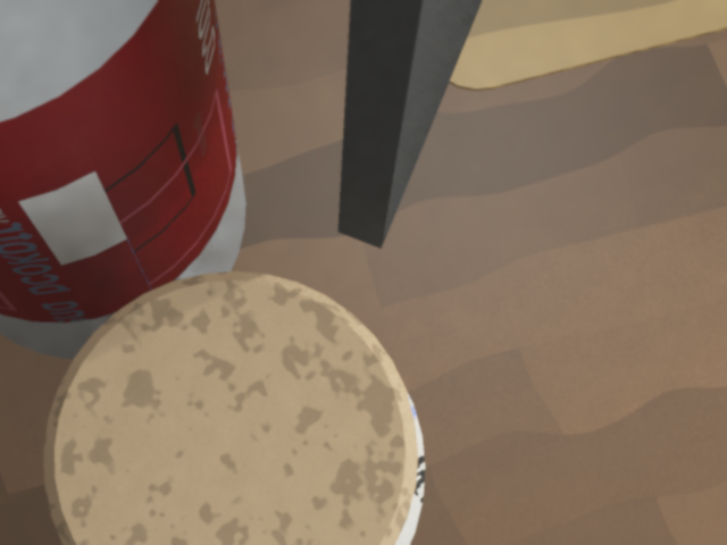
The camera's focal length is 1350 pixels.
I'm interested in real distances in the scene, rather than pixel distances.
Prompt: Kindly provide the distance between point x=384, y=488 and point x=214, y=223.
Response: about 10.3 centimeters

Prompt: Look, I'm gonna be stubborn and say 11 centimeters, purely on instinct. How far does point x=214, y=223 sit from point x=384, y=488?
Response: about 10.3 centimeters

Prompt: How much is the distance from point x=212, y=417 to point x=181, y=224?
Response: about 7.1 centimeters

